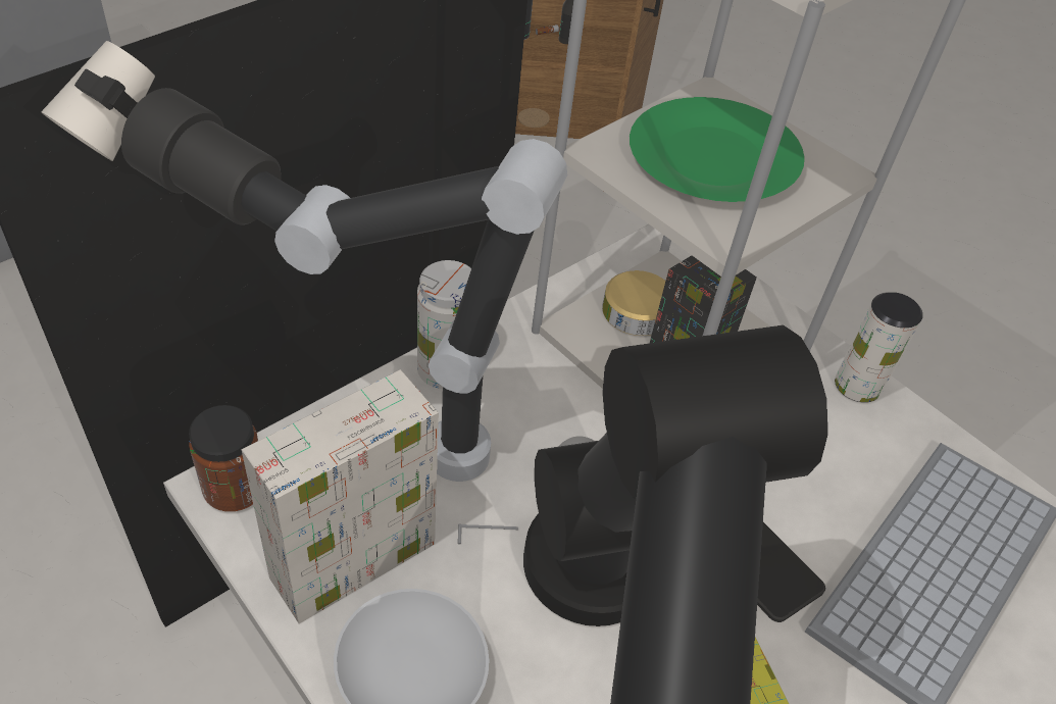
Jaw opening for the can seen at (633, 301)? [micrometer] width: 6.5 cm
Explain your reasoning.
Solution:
Real size ≈ 6.5 cm (from the question)
There's nothing to calculate: the width is 6.5 cm.
